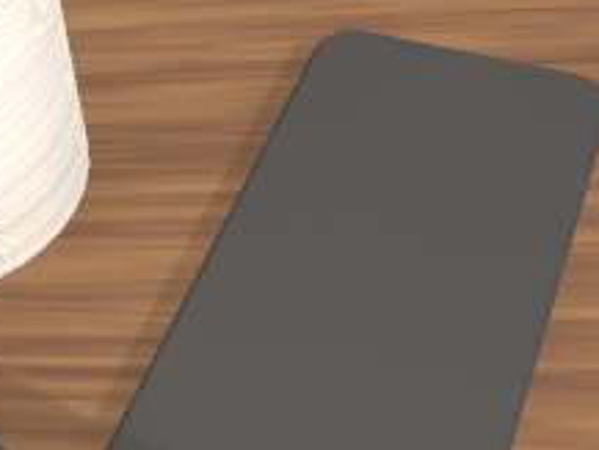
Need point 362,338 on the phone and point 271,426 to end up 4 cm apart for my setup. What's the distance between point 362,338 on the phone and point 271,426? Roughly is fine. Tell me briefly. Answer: Around 3 cm.
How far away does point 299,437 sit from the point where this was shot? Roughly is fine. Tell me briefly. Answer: Depth: 19 cm.
